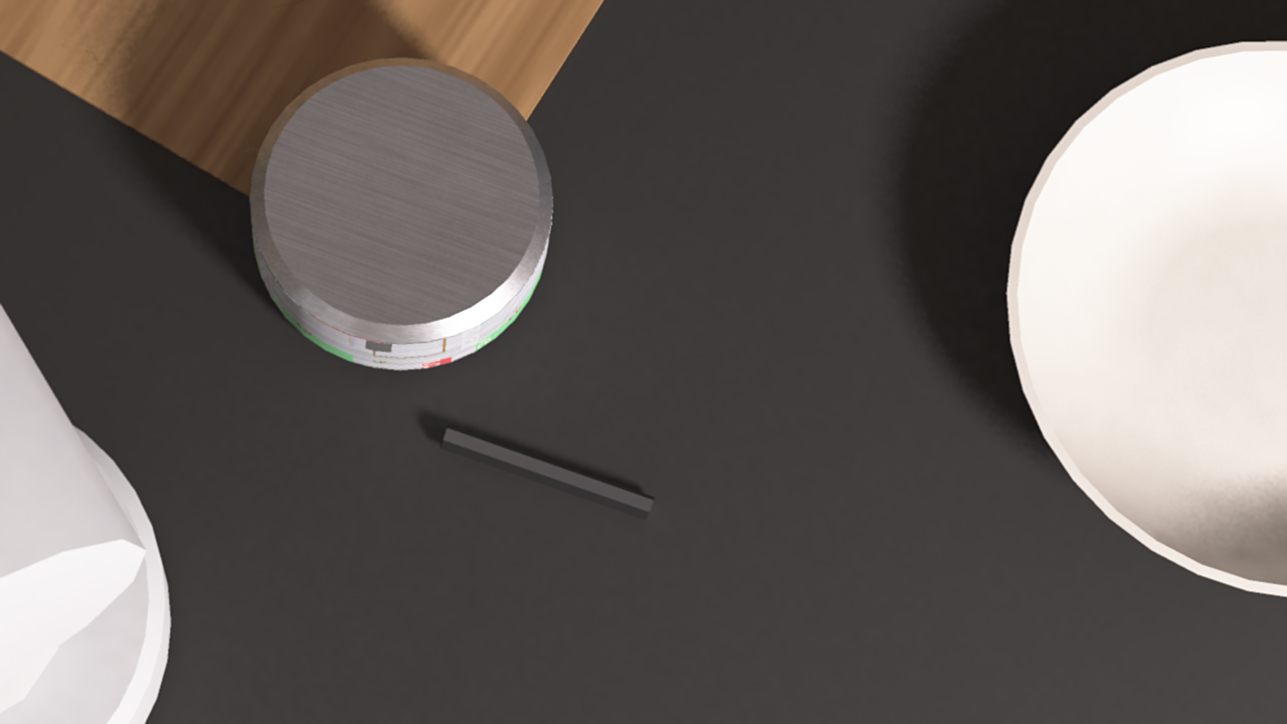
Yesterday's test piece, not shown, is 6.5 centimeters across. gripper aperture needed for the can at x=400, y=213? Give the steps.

Distance ≈ 90.9 cm
Opposite edges: (252, 225), (552, 202)
Size in the image = √((552 − 252)² + (225 − 202)²) = 301 px
Focal length ≈ 3240 px
Physical size = distance × size in the image ÷ focal length = 90.9 × 301 ÷ 3240 = 8.4 cm
